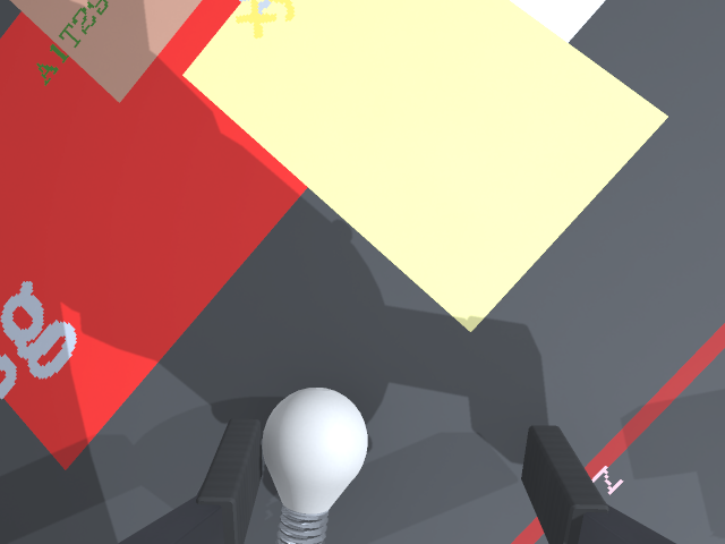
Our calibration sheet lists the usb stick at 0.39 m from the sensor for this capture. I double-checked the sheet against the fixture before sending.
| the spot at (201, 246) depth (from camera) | 0.149 m. |
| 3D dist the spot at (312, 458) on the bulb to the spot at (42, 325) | 0.1 m. |
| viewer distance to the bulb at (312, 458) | 0.114 m. |
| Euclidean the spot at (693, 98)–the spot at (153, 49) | 0.149 m. |
